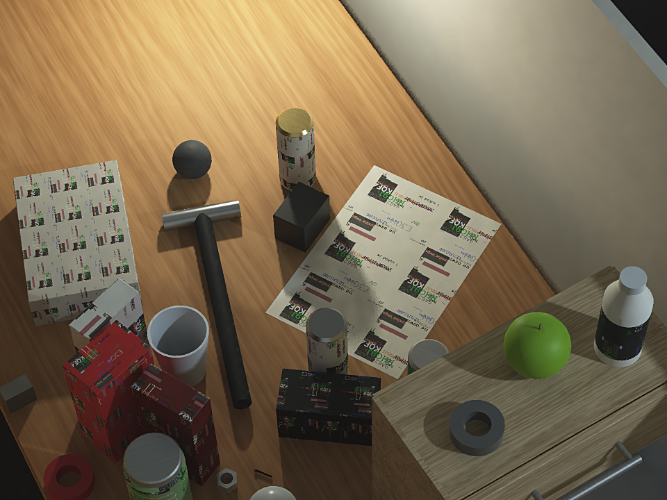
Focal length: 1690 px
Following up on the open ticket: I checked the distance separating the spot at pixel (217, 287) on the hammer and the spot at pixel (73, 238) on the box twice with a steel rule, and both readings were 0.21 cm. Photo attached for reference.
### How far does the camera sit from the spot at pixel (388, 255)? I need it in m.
Its depth is about 2.37 m.

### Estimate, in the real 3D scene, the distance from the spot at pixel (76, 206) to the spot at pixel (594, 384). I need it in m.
About 0.81 m, straight-line.

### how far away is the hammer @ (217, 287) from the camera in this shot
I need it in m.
It's 2.32 m away.

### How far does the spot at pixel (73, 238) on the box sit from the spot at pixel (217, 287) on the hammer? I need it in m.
0.21 cm can't be right. It looks like about 0.21 m.

